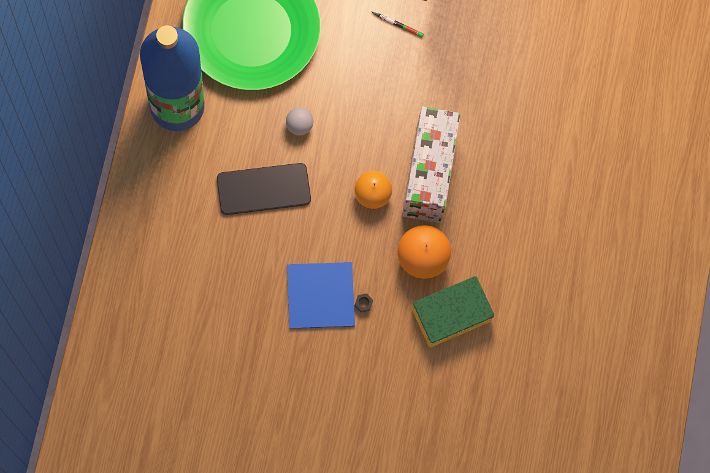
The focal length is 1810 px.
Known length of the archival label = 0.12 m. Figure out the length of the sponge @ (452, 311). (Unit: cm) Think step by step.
Distance from the camera ≈ 280.9 cm
Edges: (419, 325), (486, 297)
Size in the image = √((486 − 419)² + (325 − 297)²) = 73 px
Physical size = distance from the camera × size in the image / focal length = 280.9 × 73 / 1810 = 11.3 cm
